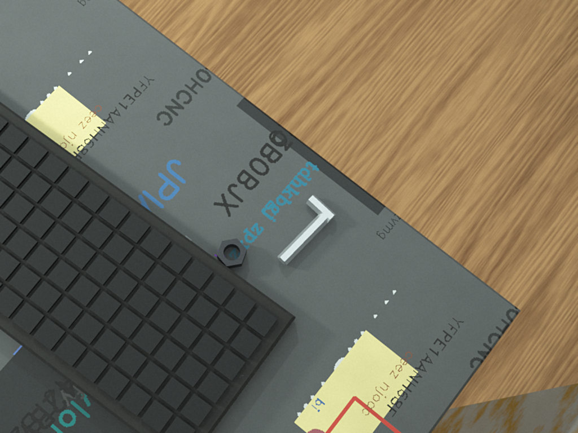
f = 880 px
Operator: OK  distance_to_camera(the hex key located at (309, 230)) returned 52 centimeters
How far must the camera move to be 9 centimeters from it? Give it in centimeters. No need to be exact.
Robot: 43
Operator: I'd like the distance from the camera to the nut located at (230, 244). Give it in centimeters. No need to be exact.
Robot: 52
